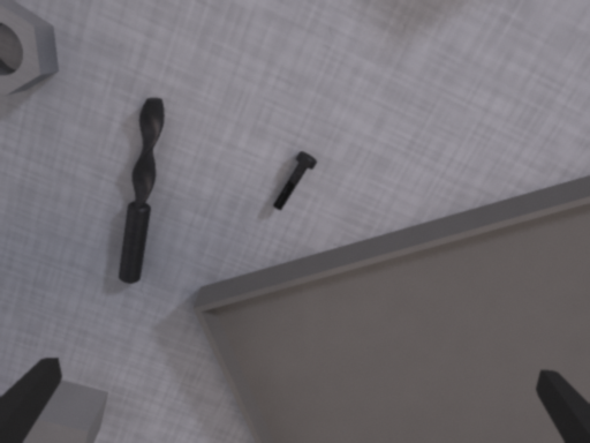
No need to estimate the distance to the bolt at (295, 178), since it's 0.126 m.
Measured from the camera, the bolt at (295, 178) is 0.126 m away.
